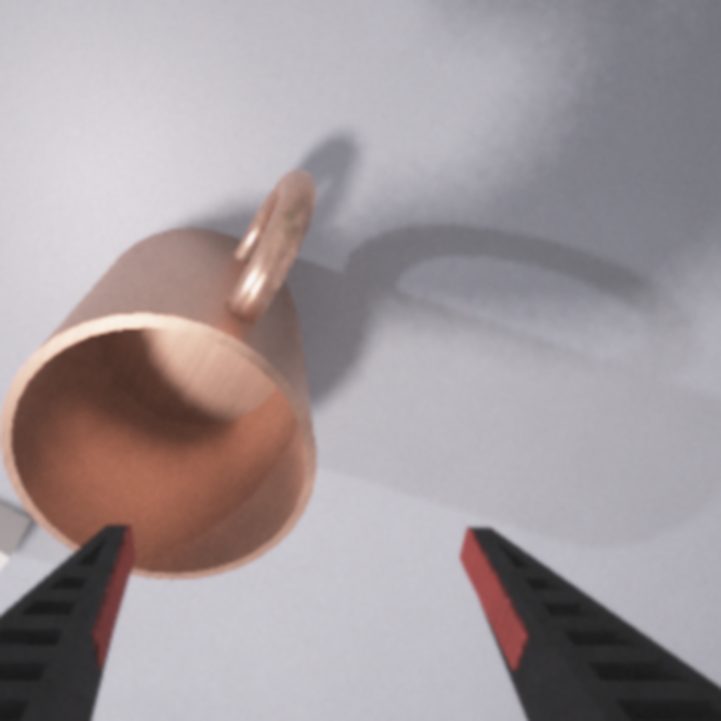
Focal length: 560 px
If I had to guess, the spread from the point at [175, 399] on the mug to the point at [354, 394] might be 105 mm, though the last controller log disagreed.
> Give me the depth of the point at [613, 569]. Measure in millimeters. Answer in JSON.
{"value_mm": 332}
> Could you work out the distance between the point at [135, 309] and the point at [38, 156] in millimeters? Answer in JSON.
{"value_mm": 113}
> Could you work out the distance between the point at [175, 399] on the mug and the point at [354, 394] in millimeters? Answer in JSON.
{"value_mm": 82}
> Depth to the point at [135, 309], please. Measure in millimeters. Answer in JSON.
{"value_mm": 136}
